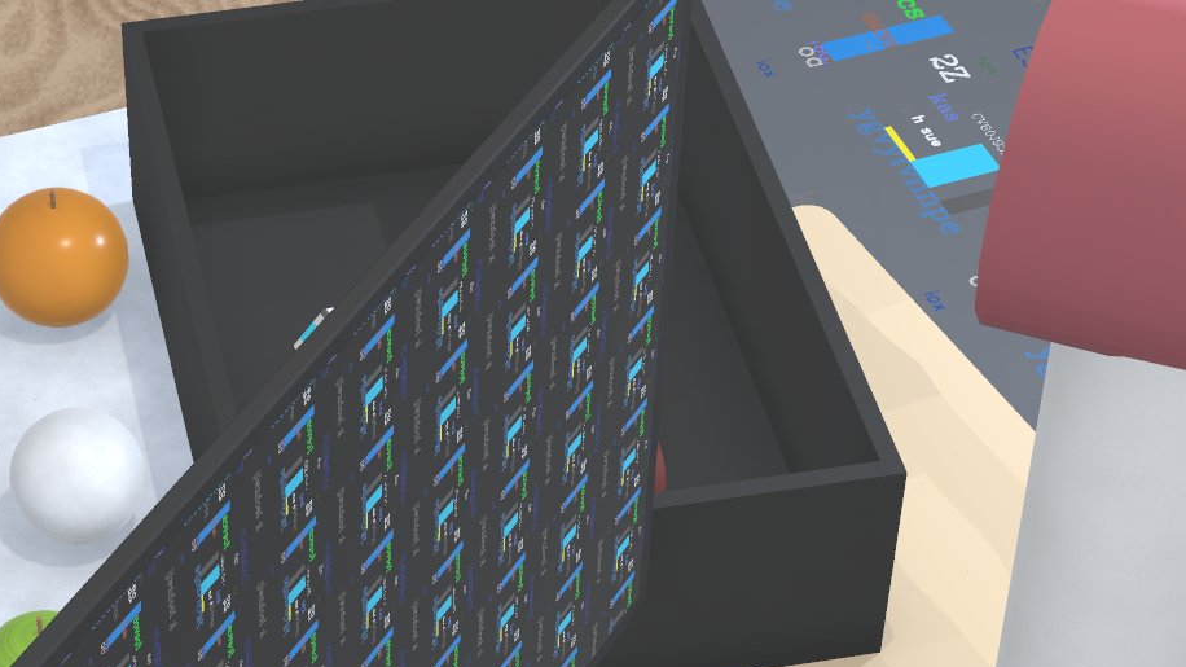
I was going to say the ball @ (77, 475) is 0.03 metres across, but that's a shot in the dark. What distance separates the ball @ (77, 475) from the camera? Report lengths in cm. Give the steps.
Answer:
Real size ≈ 6.5 cm
Edge pixels: (9, 475), (144, 475)
Size in the image = 144 - 9 = 135 px
Focal length ≈ 3540 px
Distance from the camera = focal length × real size / size in the image = 3540 × 6.5 / 135 = 170.4 cm
